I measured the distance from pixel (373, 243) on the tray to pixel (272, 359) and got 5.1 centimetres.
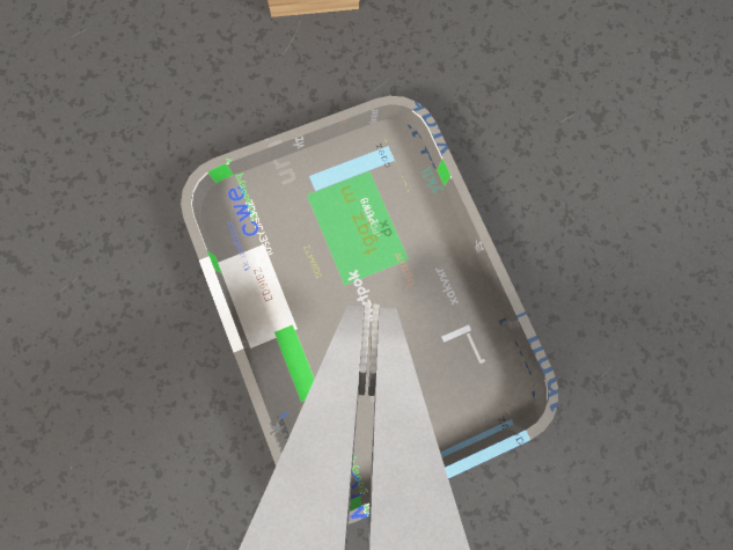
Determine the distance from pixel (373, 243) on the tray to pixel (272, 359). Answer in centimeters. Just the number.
5.1
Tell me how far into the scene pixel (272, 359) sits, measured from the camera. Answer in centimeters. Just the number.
14.6
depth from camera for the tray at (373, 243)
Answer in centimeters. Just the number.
15.4
